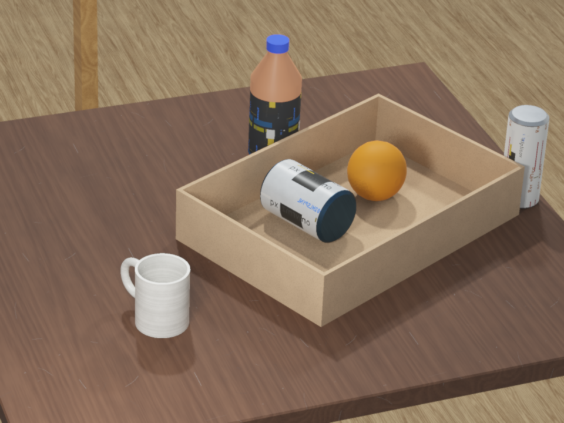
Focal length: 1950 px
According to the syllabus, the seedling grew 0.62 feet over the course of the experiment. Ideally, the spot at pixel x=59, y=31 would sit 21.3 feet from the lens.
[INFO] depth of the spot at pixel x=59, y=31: 16.1 feet
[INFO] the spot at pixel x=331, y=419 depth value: 7.4 feet
